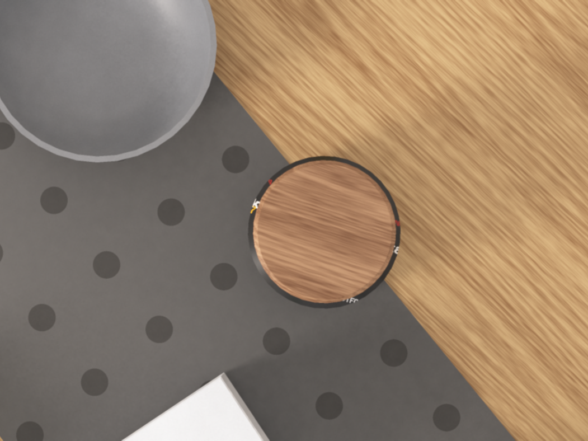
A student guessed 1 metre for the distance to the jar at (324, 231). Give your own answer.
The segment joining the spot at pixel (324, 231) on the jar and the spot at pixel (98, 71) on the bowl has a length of 0.19 metres.
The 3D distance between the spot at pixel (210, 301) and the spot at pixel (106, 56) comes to 0.14 metres.
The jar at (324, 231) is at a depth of 1.15 metres.
